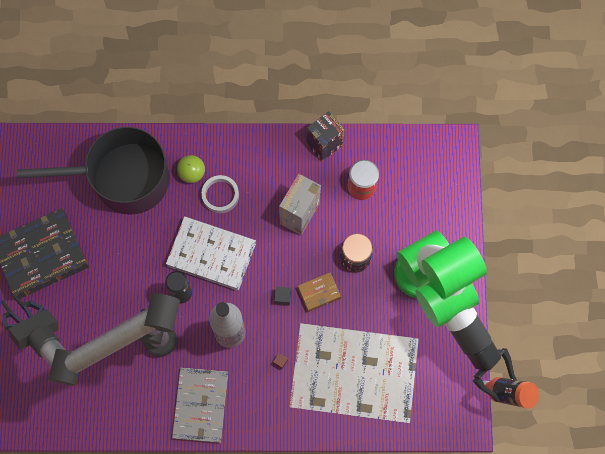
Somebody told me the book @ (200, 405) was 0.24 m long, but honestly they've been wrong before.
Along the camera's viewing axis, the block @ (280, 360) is 2.71 m out.
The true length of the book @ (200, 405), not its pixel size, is 0.17 m.
